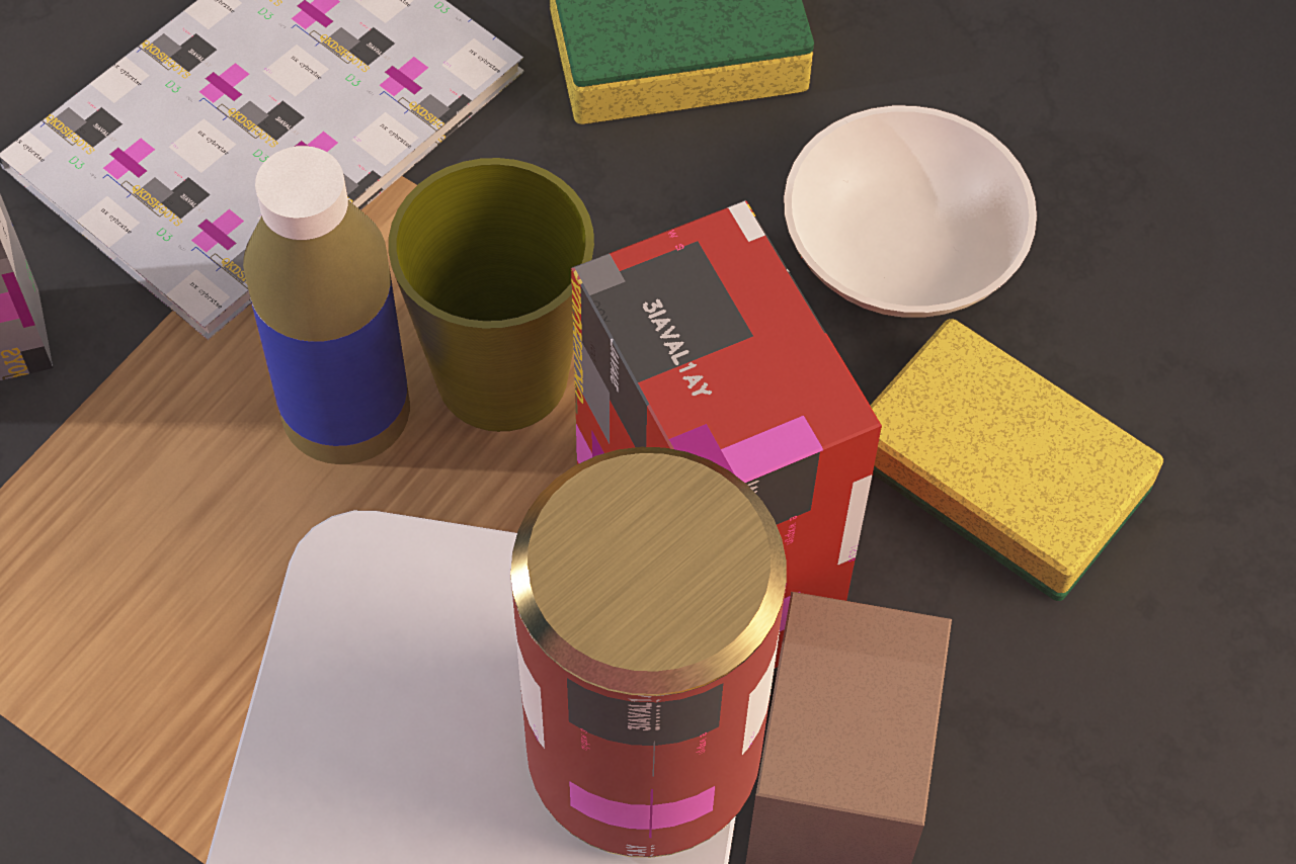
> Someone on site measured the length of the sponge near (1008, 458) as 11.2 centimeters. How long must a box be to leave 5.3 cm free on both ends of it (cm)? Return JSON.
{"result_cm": 21.8}
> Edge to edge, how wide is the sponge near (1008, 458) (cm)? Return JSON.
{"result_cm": 7.5}
